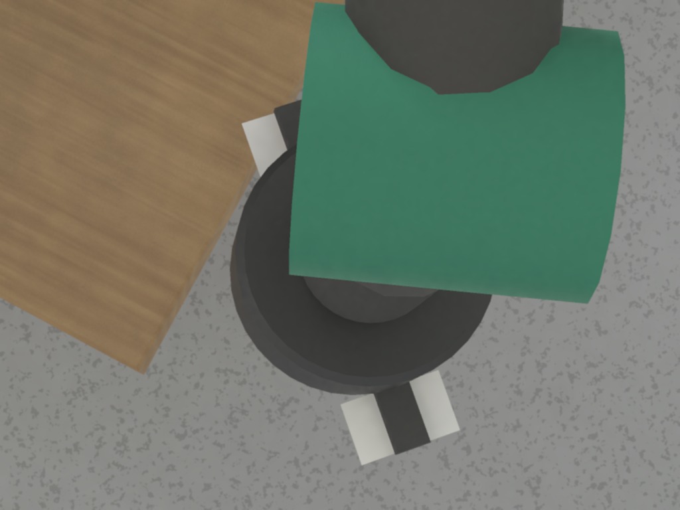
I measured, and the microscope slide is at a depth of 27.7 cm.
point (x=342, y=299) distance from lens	45.8 cm
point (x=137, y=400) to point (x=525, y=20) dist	123.7 cm
